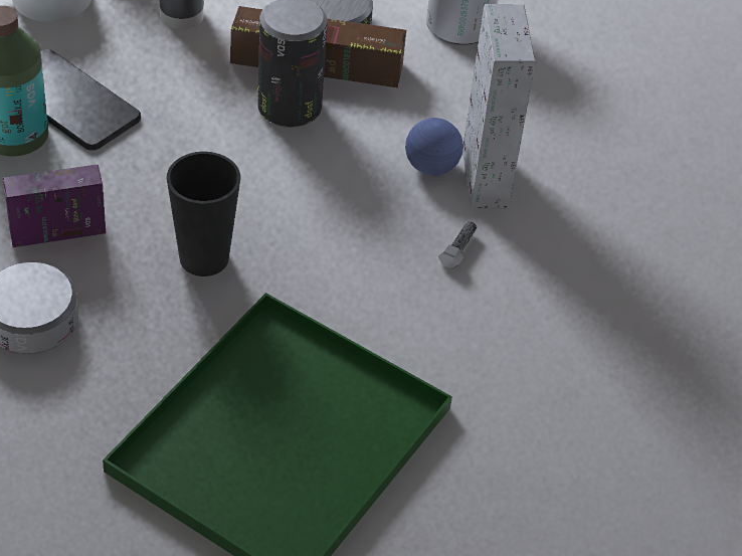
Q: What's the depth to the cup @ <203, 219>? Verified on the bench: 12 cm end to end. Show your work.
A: Actual size = 12.0 cm (from the question)
Edge pixels: (203, 152), (203, 275)
Apparent size = 275 − 152 = 123 px
Focal length ≈ 1630 px
Distance from the camera = focal length × actual size / apparent size = 1630 × 12.0 / 123 = 159.0 cm
